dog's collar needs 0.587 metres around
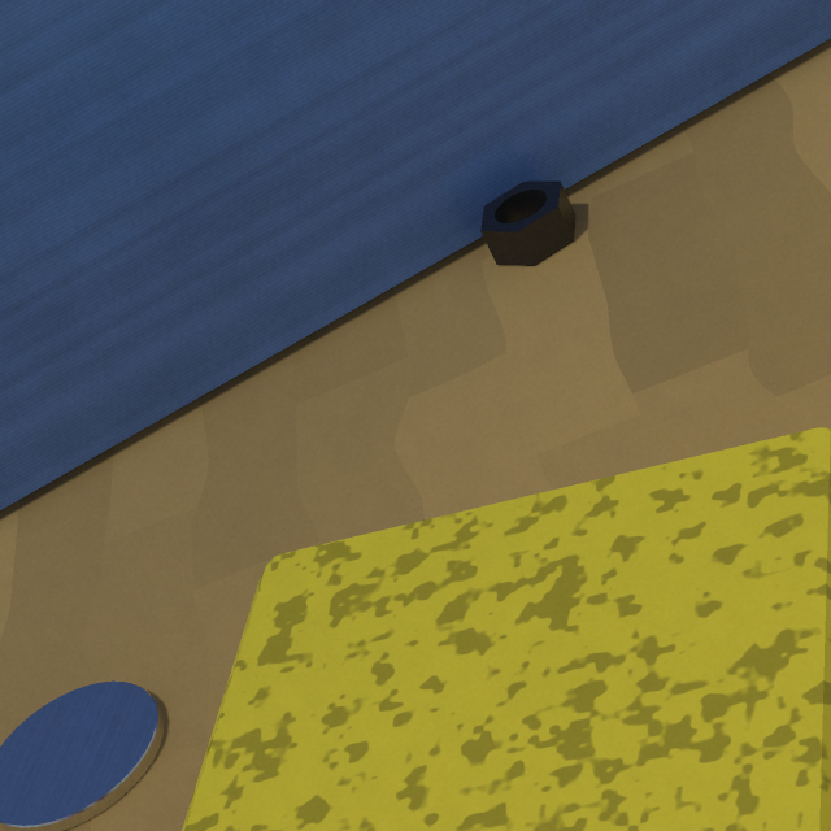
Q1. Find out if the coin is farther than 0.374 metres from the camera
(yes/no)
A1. no

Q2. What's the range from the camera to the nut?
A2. I'd say 0.356 metres.

